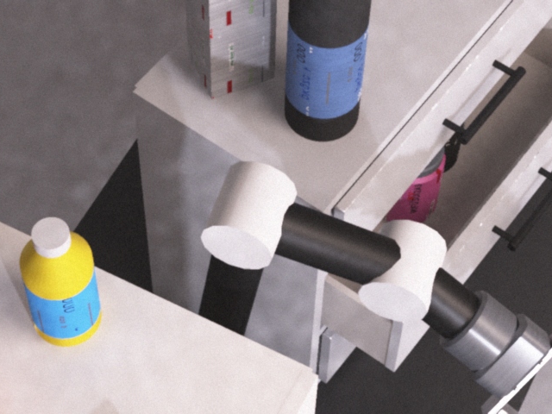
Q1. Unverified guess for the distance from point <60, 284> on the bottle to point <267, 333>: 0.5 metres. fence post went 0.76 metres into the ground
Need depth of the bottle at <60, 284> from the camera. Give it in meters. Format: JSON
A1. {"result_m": 1.2}

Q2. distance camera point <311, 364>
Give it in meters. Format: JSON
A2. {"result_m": 1.8}

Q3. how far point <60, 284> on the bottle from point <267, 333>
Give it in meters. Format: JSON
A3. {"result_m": 0.6}

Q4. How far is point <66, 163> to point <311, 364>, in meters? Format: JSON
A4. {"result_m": 1.4}

